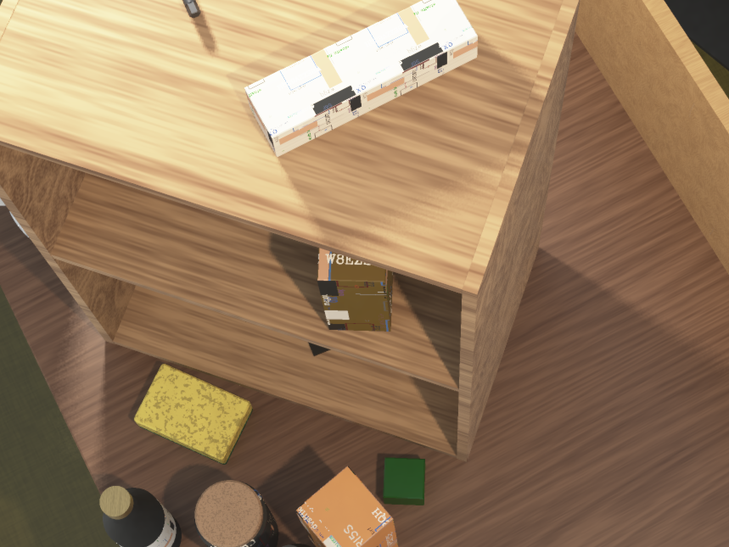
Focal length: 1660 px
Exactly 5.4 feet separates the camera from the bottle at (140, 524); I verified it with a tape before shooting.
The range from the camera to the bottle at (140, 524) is 5.4 feet.
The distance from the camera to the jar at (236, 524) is 5.4 feet.
